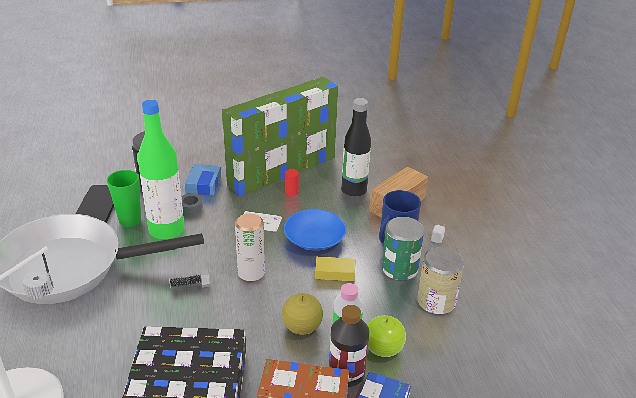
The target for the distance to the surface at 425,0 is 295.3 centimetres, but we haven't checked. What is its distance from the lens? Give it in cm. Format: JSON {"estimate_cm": 260.9}
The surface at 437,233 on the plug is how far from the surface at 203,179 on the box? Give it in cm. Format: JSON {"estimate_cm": 54.5}
